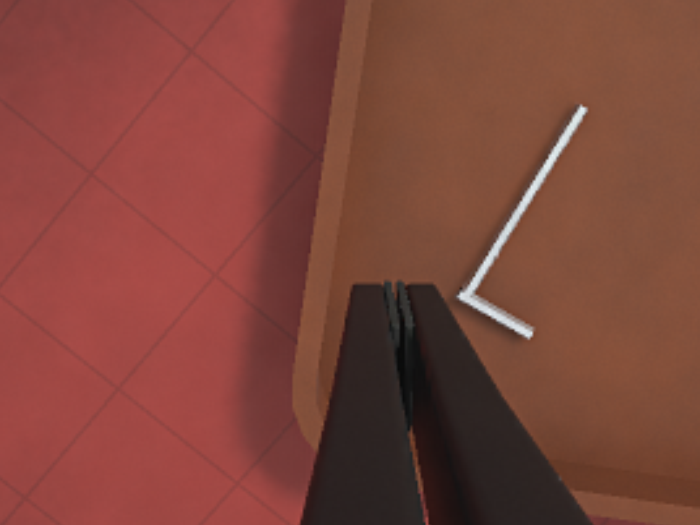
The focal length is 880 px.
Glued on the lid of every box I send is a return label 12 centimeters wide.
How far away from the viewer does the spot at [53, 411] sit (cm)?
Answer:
30
